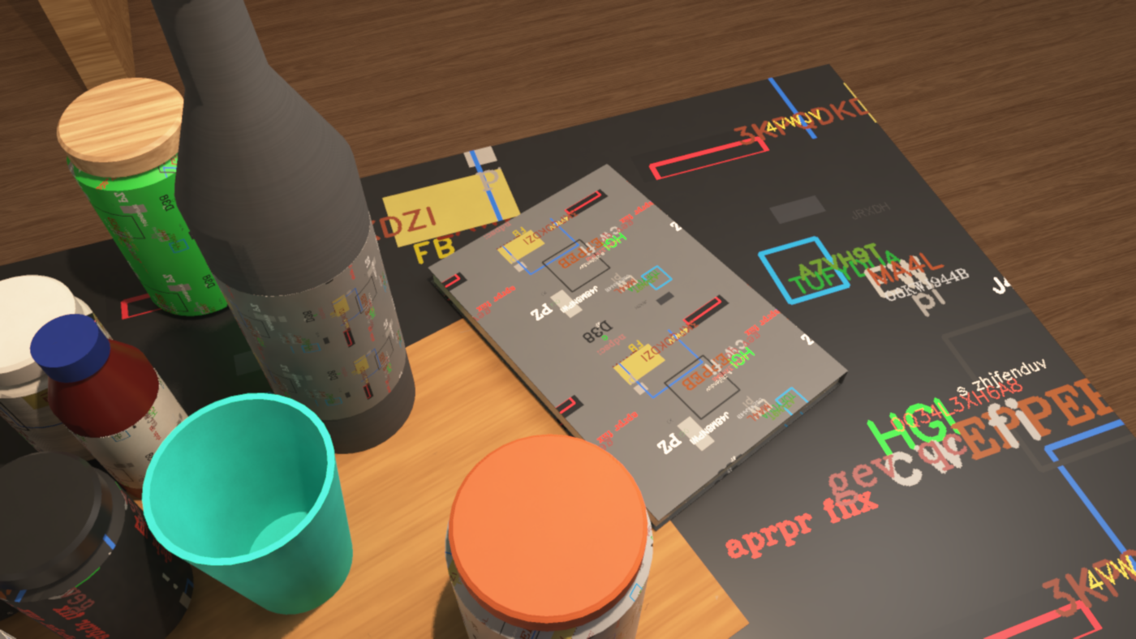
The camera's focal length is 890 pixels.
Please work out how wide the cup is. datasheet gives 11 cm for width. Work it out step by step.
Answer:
Physical size = 11.0 cm (your figure)
There's nothing to calculate: the width is 11.0 cm.
